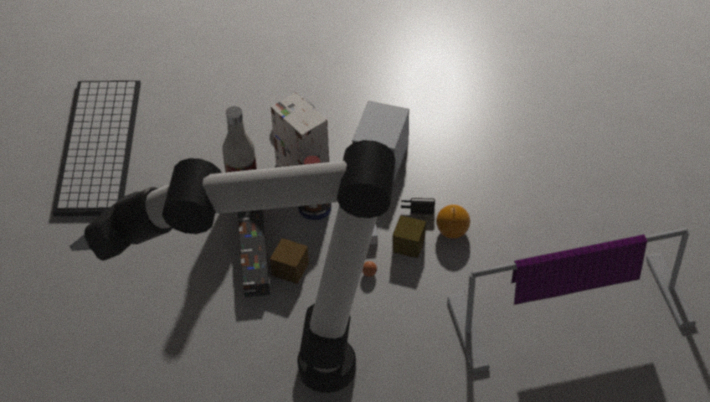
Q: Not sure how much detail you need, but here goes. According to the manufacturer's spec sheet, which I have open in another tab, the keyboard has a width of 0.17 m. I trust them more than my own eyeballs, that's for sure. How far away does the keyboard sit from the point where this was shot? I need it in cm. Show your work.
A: Physical size = 17.0 cm (your figure)
Opposite edges: (66, 142), (130, 154)
Size in the image = sqrt((130 - 66)^2 + (154 - 142)^2) = 65 px
Focal length: about 1330 px
Distance = focal length * physical size / size in the image = 1330 * 17.0 / 65 = 347.8 cm
